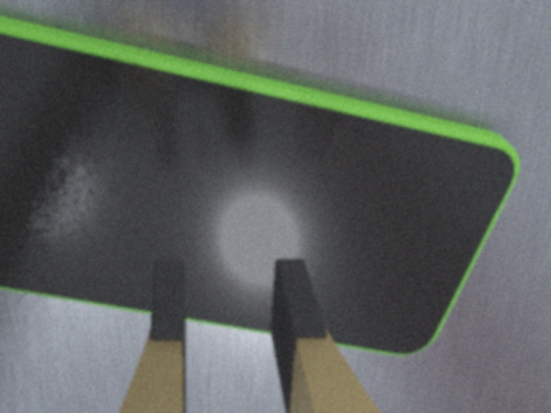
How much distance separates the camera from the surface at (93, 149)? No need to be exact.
17 centimeters

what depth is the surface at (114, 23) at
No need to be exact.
17 centimeters

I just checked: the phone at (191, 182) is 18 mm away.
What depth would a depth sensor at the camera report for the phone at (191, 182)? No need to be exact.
Roughly 18 centimeters. The 18 mm figure must have the wrong number or unit.

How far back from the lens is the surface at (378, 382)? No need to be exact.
23 centimeters

